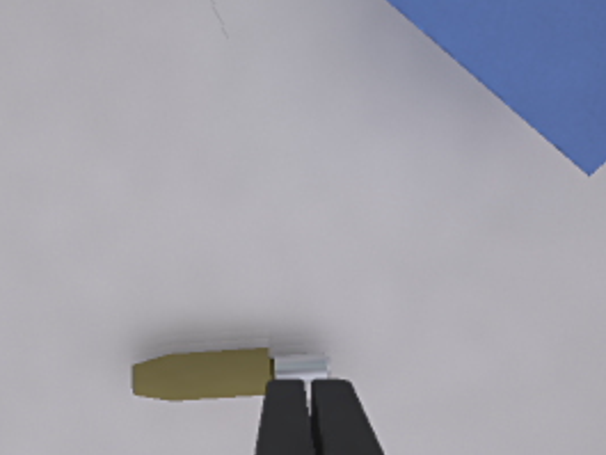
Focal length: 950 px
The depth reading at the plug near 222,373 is 17 centimeters.
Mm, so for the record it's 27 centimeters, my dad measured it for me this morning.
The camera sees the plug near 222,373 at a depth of 27 centimeters.
